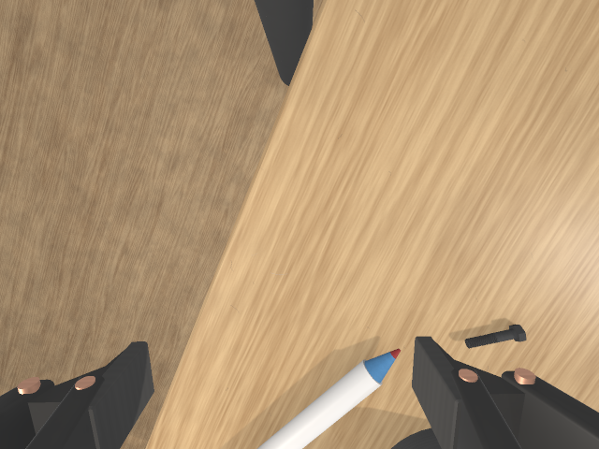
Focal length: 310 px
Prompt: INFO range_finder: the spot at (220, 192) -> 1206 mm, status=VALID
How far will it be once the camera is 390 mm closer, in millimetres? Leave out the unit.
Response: 816

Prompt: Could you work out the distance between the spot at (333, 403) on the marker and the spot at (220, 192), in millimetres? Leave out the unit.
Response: 1059

